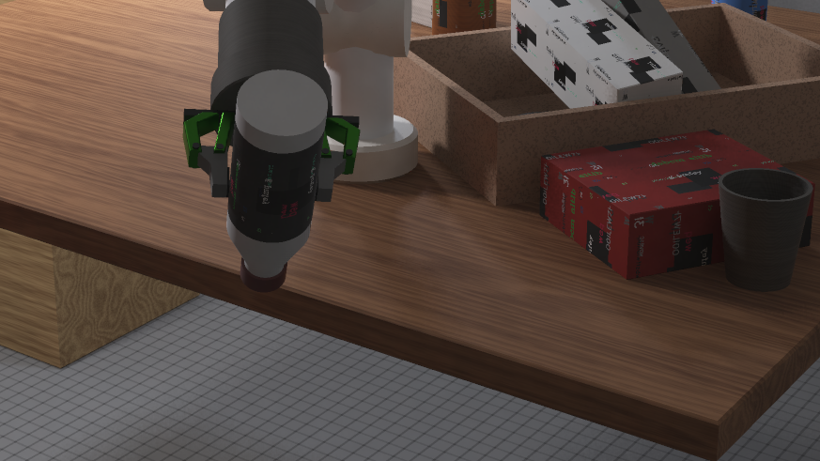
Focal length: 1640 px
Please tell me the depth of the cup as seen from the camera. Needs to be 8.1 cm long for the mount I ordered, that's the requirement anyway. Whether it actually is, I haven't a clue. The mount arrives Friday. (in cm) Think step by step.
True size ≈ 9.5 cm
Opposite edges: (765, 168), (765, 291)
Apparent size = 291 − 168 = 123 px
Depth = focal length × true size ÷ apparent size = 1640 × 9.5 ÷ 123 = 126.7 cm
